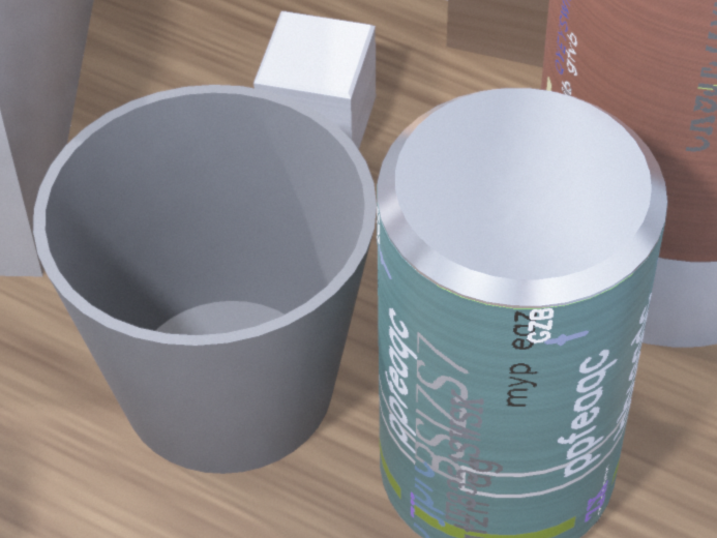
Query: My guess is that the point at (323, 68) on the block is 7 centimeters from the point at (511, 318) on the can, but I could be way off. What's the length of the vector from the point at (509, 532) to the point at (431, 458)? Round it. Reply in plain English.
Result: The straight-line distance between the point at (509, 532) and the point at (431, 458) is 3 centimeters.
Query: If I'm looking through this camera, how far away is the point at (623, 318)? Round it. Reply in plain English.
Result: The camera sees the point at (623, 318) at a depth of 40 centimeters.
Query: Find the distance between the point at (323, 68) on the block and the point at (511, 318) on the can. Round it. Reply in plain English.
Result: The Euclidean distance from the point at (323, 68) on the block to the point at (511, 318) on the can measures 18 centimeters.
